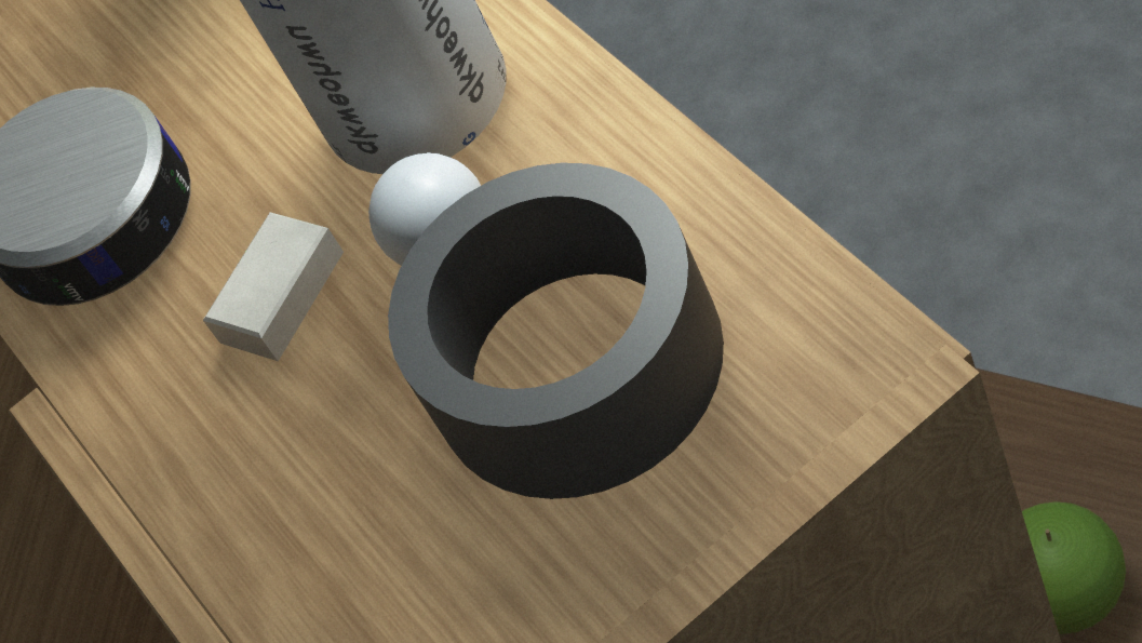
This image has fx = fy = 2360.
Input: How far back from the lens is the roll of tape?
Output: Roughly 82.6 cm from the viewpoint.
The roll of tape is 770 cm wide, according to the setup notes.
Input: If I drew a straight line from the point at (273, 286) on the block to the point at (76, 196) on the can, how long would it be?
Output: Roughly 9.2 cm.
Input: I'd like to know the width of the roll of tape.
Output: I think there's been a mix-up: it looks like 10 cm, not 770 cm.
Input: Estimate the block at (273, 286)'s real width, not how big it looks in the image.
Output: Approximately 3.1 cm.
